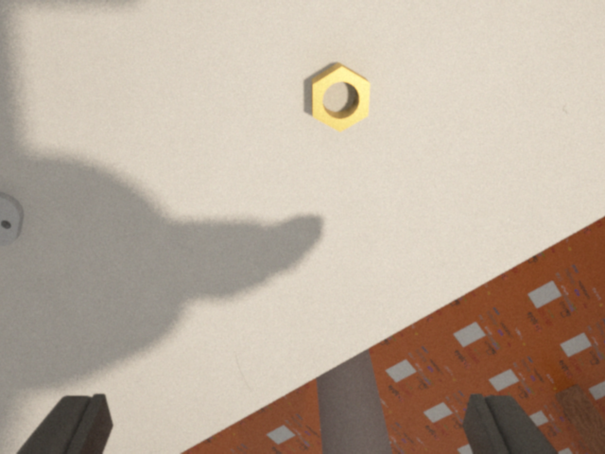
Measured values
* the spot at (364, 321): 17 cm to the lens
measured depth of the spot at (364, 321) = 17 cm
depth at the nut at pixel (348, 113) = 13 cm
